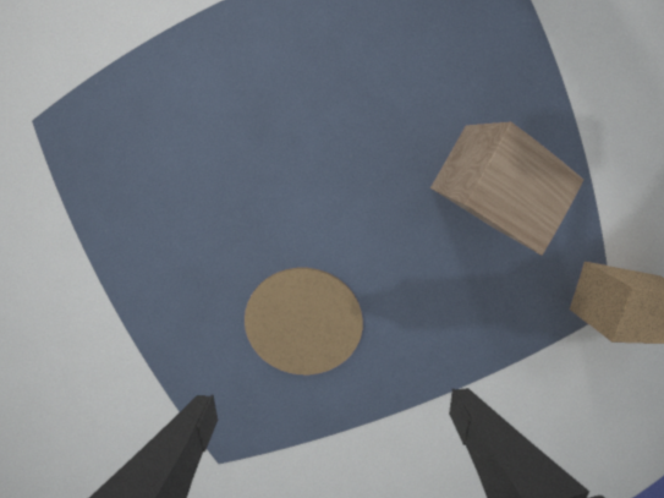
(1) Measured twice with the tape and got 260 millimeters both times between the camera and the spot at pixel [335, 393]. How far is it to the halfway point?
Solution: 130 millimeters.
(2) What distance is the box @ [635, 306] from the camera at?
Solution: 190 millimeters.
